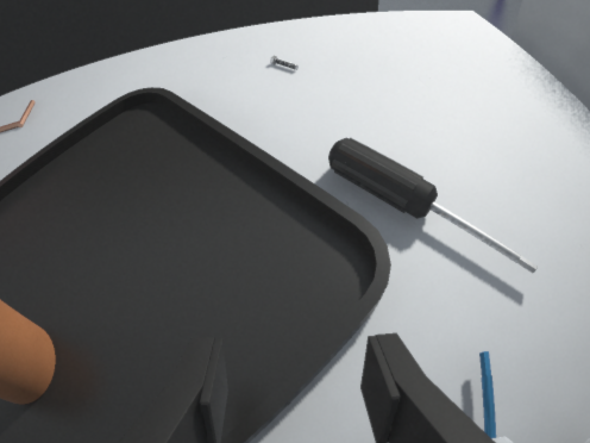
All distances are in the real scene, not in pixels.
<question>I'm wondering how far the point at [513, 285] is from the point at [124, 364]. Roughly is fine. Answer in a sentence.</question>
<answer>The 3D distance between the point at [124, 364] and the point at [513, 285] comes to 18 centimetres.</answer>
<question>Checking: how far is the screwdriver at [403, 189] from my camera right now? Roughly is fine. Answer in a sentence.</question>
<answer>The distance between the lens and the screwdriver at [403, 189] is 16 centimetres.</answer>
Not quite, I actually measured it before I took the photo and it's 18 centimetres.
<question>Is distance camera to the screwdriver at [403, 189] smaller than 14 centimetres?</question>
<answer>no</answer>
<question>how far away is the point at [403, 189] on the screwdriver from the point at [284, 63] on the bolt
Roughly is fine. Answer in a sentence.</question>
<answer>Going straight from the point at [284, 63] on the bolt to the point at [403, 189] on the screwdriver covers 16 centimetres.</answer>
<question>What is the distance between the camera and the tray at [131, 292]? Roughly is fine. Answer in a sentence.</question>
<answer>In camera coordinates, the tray at [131, 292] has a depth of 17 centimetres.</answer>
